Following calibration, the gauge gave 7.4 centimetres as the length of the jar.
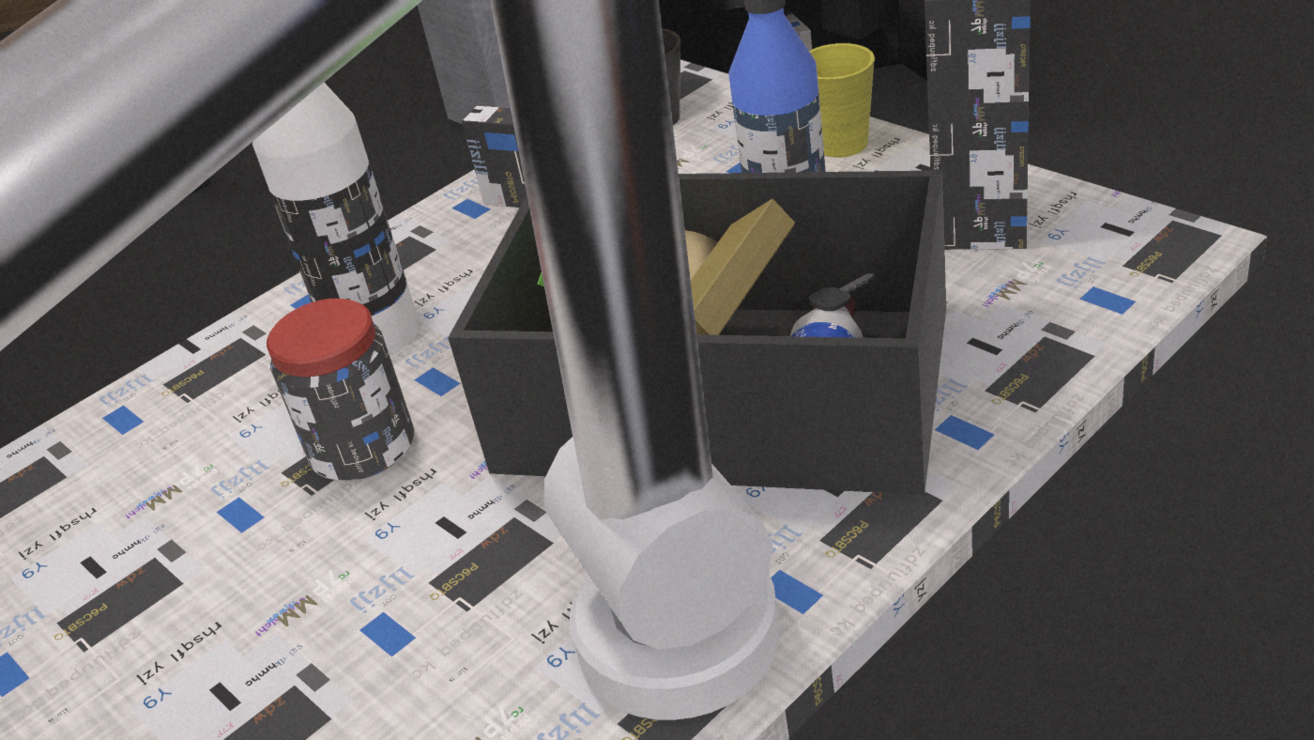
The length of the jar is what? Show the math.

True size ≈ 7.4 cm (given)
No estimate is needed, so the answer is 7.4 cm.
